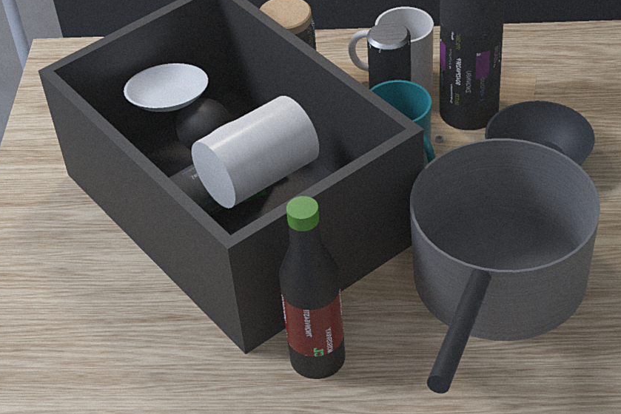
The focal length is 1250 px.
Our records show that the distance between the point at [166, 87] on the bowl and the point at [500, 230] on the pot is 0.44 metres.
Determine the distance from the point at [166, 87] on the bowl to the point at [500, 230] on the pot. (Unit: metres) 0.44 metres
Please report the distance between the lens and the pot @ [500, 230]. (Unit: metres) It's 1.46 metres away.
